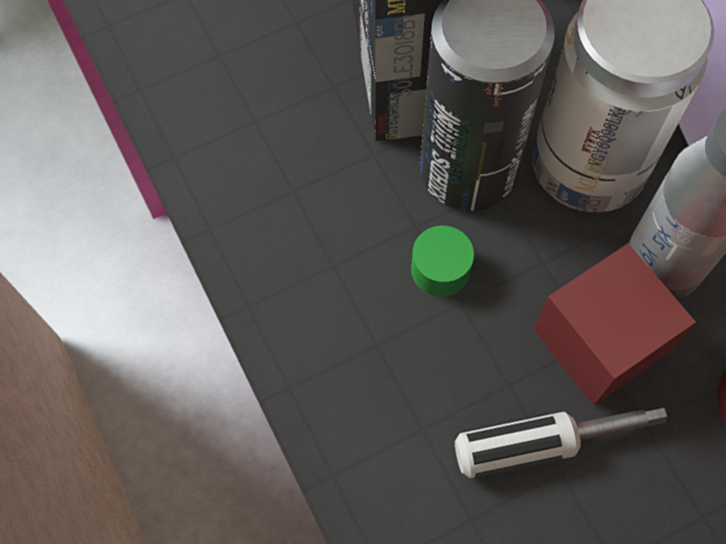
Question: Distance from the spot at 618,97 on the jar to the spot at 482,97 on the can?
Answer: 6.1 cm

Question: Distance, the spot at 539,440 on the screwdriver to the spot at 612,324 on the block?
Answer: 6.5 cm

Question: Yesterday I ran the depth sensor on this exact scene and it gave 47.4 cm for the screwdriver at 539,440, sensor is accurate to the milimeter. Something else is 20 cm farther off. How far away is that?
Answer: 67.4 cm

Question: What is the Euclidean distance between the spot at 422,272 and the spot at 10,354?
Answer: 61.1 cm

